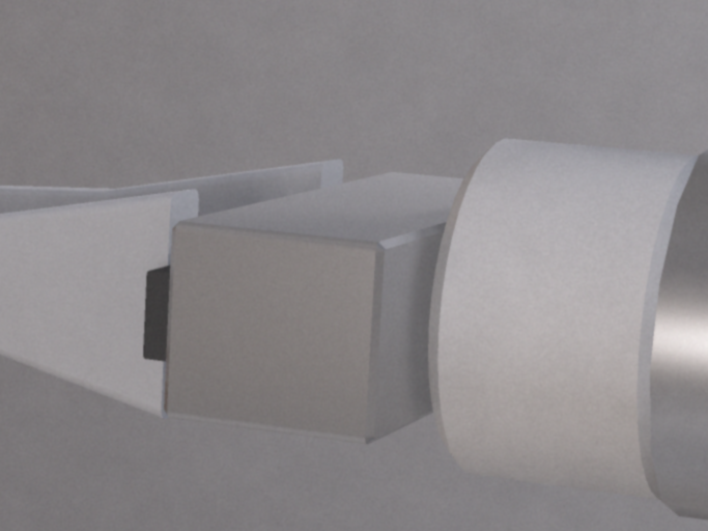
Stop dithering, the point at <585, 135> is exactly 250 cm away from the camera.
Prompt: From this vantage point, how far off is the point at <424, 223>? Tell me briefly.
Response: The distance from the camera to the point at <424, 223> is 46.1 cm.

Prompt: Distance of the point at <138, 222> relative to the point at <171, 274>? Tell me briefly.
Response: The 3D distance between the point at <171, 274> and the point at <138, 222> comes to 1.8 cm.

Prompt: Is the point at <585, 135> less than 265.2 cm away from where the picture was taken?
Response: yes

